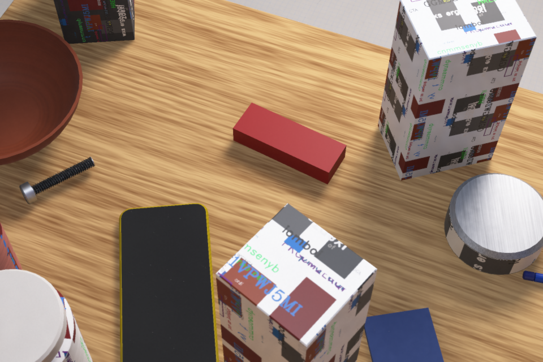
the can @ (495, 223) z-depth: 74.4 cm.
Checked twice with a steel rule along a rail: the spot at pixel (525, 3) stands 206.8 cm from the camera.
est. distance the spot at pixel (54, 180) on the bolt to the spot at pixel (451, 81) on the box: 35.3 cm.
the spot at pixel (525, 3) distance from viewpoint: 206.8 cm.
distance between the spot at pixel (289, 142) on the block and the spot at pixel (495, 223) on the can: 19.4 cm.
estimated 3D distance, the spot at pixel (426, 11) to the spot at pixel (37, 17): 42.2 cm.
